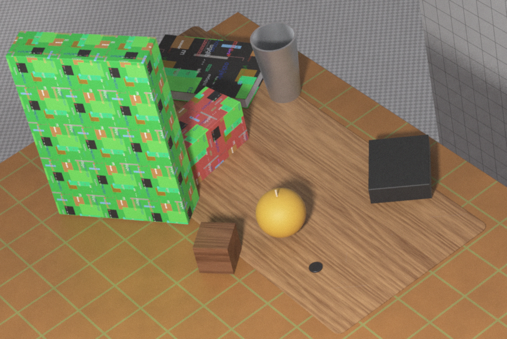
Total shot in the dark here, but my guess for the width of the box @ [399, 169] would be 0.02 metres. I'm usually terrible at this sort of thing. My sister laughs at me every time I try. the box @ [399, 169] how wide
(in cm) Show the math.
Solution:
Depth ≈ 249.2 cm
Edge pixels: (368, 171), (430, 166)
Size in the image = √((430 − 368)² + (171 − 166)²) = 62 px
Focal length ≈ 1850 px
Real size = depth × size in the image / focal length = 249.2 × 62 / 1850 = 8.4 cm
